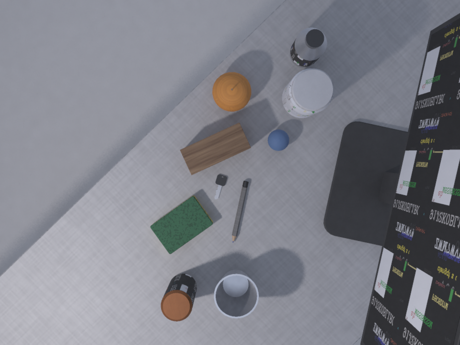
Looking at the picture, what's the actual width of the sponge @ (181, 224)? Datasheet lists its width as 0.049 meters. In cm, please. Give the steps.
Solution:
True size = 4.9 cm (your figure)
No estimate is needed, so the answer is 4.9 cm.
